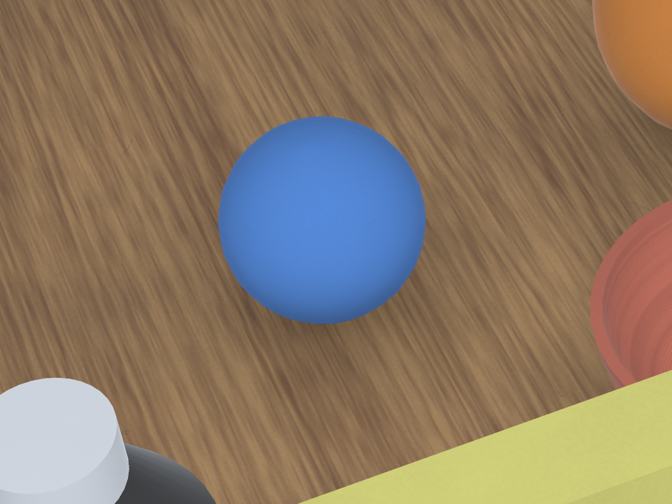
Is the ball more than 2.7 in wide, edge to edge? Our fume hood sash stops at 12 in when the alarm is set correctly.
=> No
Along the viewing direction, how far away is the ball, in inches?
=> Close to 25.1 in.
